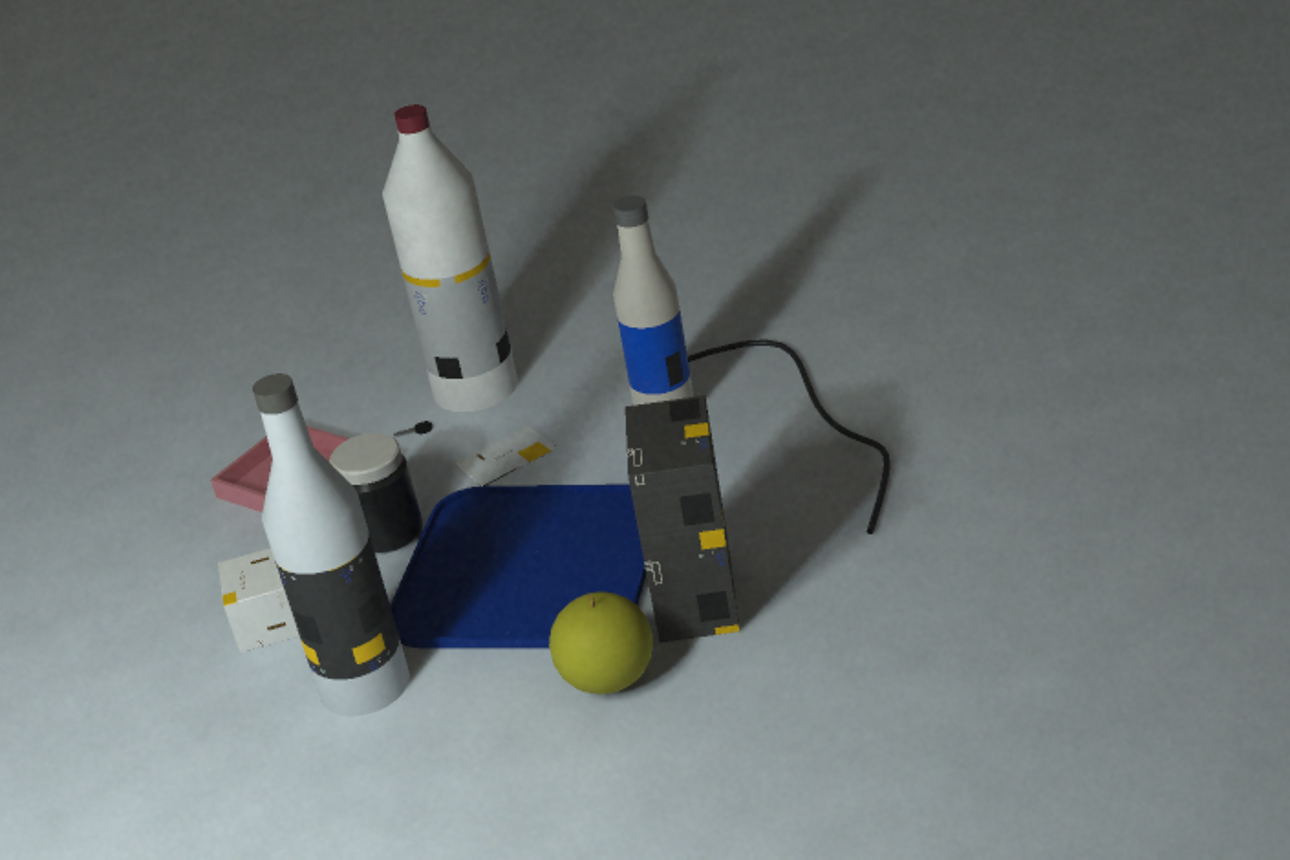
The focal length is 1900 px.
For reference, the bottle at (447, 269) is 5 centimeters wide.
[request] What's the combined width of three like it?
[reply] 15 centimeters.
